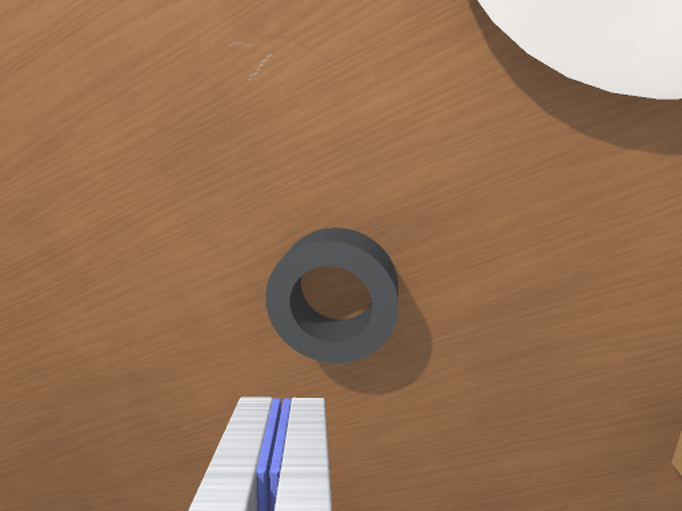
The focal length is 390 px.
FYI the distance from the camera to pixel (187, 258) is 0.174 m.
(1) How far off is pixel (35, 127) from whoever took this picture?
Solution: ~0.164 m
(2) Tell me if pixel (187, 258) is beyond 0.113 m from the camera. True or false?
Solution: True
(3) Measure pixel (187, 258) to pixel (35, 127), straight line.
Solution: ~0.082 m
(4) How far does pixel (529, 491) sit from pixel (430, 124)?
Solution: ~0.179 m
